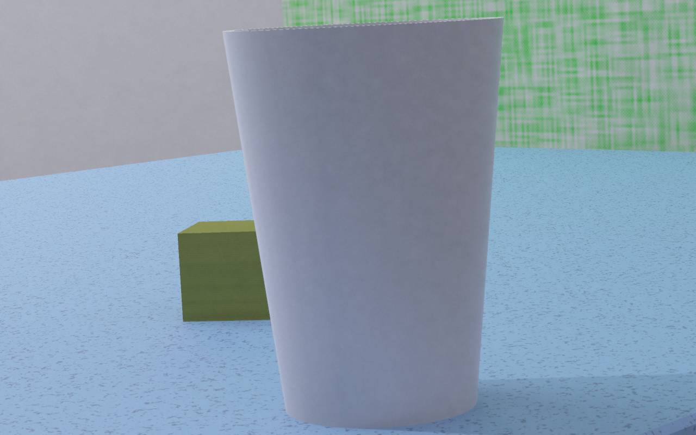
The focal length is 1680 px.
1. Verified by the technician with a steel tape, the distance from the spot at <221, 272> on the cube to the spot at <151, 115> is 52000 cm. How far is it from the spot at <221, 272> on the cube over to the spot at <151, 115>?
I think there's been a mix-up: it looks like 255.7 cm, not 52000 cm.
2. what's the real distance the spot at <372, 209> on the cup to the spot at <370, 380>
4.5 cm
